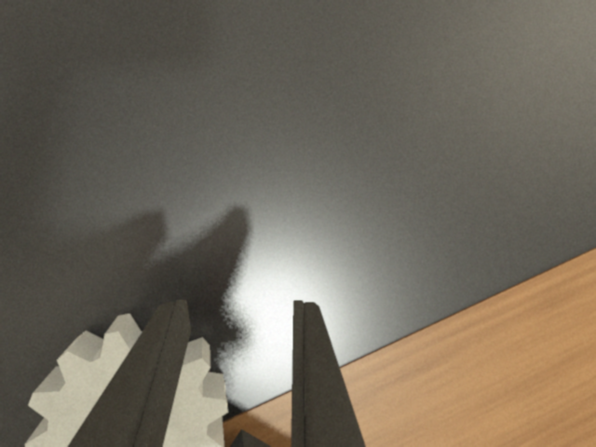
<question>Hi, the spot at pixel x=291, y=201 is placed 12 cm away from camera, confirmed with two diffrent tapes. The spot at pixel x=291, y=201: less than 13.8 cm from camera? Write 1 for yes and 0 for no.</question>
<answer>1</answer>
